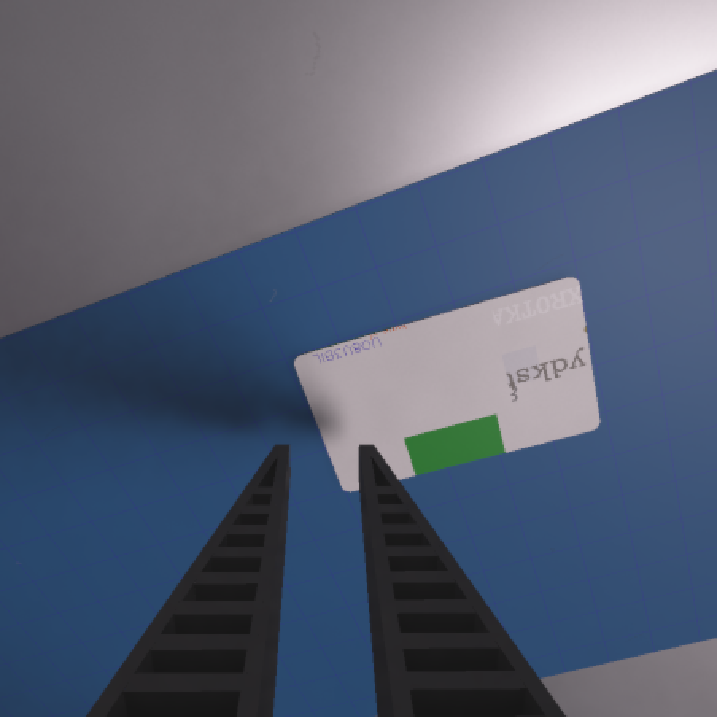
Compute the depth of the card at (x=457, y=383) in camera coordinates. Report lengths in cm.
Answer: Approx. 17.5cm.
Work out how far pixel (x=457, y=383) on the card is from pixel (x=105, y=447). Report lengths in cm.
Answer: Approx. 11.6cm.
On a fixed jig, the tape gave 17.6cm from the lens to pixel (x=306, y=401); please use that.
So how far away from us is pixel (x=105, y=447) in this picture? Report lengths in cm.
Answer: Approx. 18cm.
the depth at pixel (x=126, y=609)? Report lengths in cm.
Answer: Approx. 21.3cm.
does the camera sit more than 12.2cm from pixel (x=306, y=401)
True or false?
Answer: True.
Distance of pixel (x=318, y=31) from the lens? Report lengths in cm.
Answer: Approx. 13.1cm.
